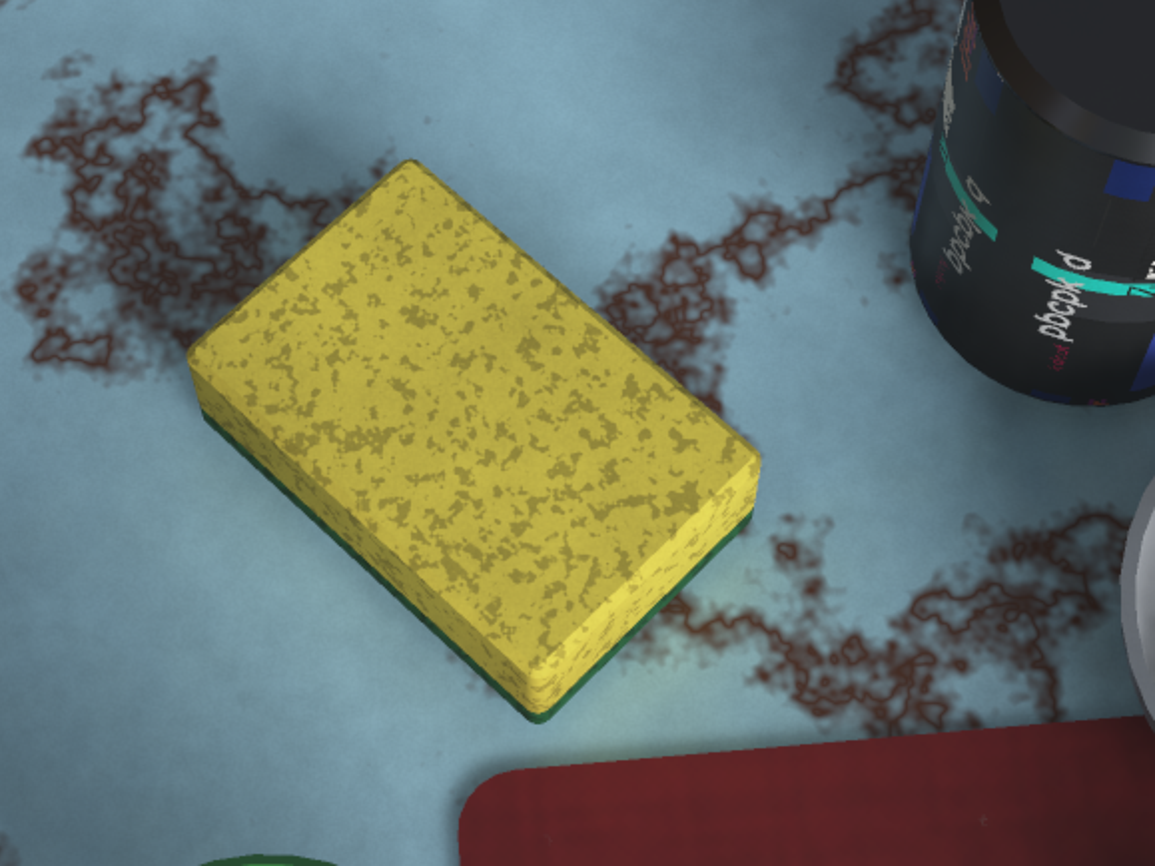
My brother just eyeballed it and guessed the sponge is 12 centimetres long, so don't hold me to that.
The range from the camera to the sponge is 56.1 centimetres.
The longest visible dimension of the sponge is 10.6 centimetres.
